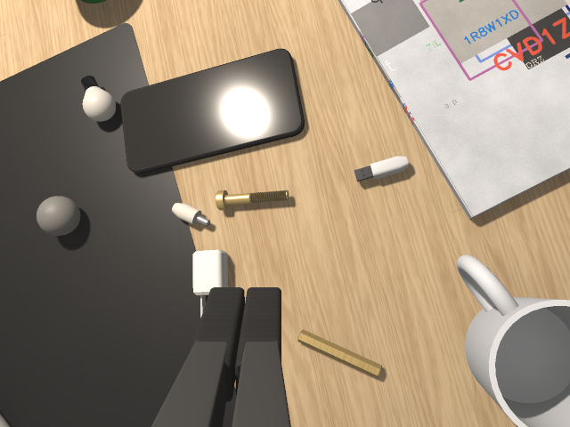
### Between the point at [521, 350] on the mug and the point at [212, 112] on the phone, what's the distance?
roughly 0.28 m

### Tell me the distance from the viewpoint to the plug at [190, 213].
roughly 0.37 m

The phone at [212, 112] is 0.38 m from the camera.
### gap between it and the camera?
0.38 m

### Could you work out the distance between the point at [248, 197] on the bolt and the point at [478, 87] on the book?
roughly 0.18 m

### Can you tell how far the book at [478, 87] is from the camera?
roughly 0.33 m

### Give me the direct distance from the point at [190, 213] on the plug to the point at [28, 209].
roughly 0.16 m

